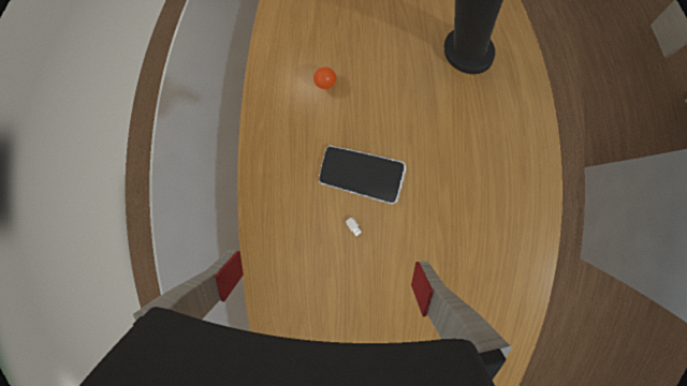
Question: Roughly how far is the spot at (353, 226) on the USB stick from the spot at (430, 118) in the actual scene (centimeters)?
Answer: 22.2

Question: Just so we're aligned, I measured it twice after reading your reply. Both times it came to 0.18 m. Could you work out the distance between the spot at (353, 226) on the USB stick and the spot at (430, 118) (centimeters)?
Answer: 18

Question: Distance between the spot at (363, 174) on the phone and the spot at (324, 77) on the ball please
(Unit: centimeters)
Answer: 14.9

